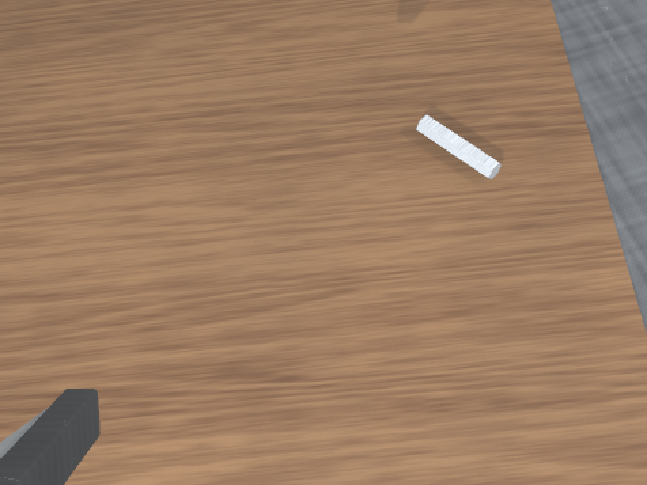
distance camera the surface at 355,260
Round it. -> 0.34 m
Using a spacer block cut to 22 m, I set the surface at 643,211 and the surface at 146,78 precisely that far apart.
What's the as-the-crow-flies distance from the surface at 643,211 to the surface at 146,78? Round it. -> That 22 m doesn't fit this picture. I'd estimate 0.24 m.
